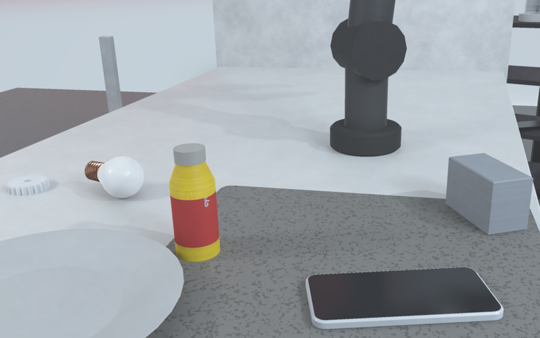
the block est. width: 9 cm
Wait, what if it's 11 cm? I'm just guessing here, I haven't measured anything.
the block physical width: 9 cm
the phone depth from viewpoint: 46 cm
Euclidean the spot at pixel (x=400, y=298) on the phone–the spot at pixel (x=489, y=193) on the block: 18 cm
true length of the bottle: 11 cm
